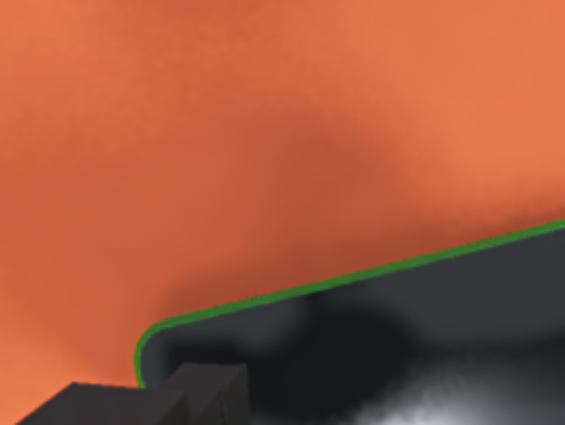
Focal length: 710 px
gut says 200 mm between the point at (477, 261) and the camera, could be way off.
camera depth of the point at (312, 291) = 161 mm
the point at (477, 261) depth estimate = 159 mm
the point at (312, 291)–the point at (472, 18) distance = 81 mm
